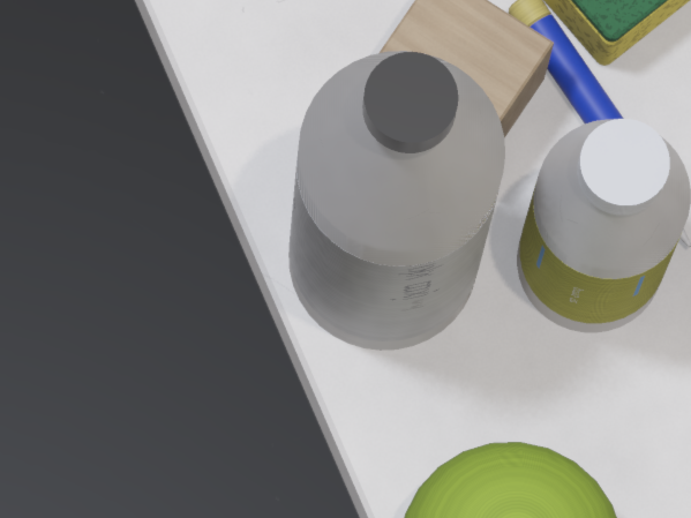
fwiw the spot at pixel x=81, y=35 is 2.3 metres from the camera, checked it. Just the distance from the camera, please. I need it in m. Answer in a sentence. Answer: That's given as 2.3 metres.
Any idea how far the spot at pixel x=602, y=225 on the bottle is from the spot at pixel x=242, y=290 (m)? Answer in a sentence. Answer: It comes to 0.88 metres.
